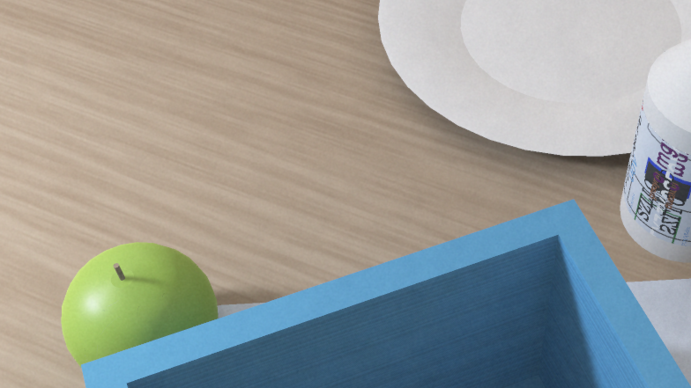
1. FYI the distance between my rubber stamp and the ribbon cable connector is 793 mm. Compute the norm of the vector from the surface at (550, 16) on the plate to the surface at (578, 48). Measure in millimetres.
35 mm
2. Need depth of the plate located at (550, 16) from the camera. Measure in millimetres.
634 mm
